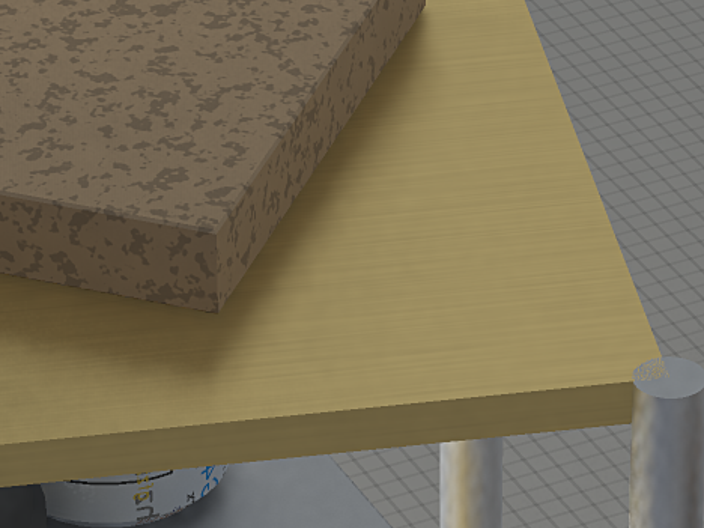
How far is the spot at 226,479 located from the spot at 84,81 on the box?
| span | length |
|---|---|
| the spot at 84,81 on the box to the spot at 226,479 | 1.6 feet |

1.6 feet

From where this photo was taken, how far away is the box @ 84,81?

5.2 feet

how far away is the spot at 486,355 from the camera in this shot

5 feet

